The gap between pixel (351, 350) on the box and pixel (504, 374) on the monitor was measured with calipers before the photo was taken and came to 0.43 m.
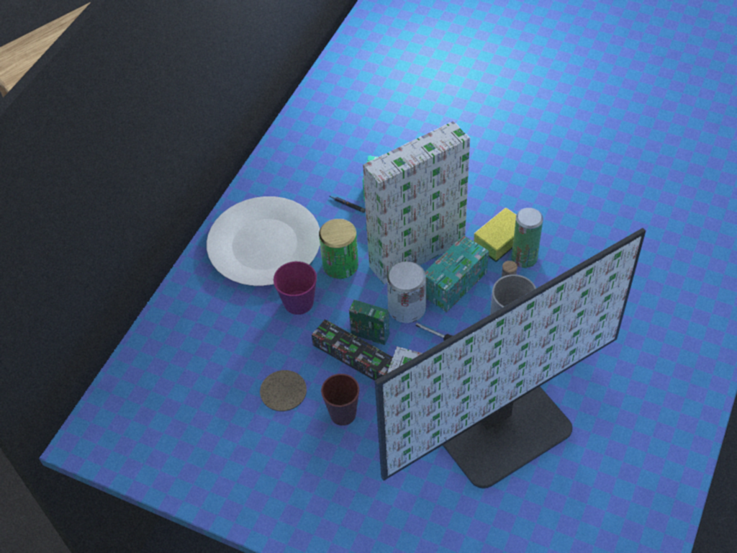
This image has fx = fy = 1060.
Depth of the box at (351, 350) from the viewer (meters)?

Depth: 2.45 m.

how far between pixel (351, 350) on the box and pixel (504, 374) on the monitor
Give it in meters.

Straight line: 0.43 m.

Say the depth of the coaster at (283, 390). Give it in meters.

2.45 m.

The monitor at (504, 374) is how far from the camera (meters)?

It's 2.17 m away.

